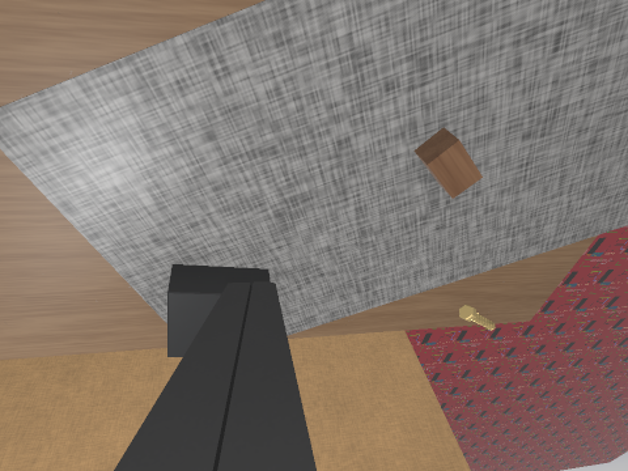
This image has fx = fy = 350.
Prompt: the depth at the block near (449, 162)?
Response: 24.7 cm

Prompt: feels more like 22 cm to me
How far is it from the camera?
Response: 24.7 cm

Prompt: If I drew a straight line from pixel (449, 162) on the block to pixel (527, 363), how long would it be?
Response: 270.7 cm

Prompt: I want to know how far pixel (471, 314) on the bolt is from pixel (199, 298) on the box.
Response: 28.5 cm

